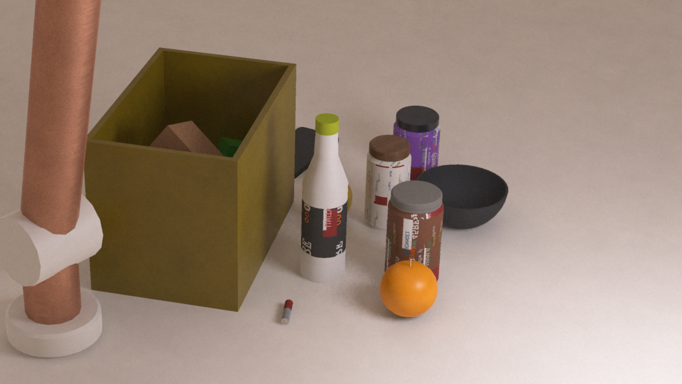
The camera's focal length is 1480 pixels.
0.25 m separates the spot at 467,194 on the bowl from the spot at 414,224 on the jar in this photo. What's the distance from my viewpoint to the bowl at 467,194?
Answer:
1.95 m
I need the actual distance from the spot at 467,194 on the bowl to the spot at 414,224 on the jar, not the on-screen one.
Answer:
0.25 m
